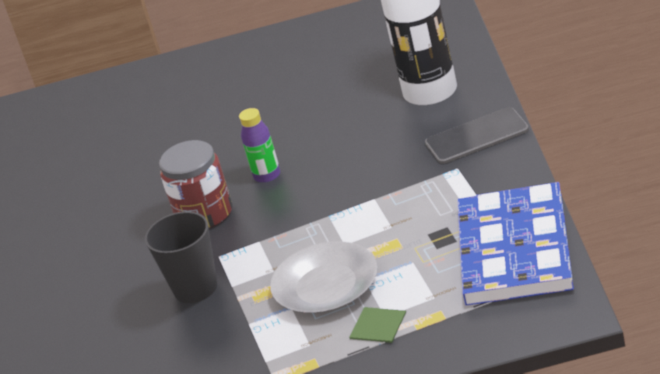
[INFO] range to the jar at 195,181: 8.5 ft
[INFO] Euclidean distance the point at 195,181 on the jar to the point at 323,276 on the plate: 0.8 ft
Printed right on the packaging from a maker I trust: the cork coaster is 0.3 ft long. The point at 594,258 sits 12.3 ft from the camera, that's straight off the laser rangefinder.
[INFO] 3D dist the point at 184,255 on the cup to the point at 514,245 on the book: 1.5 ft
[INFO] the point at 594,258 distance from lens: 12.3 ft
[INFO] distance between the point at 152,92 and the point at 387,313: 2.6 ft
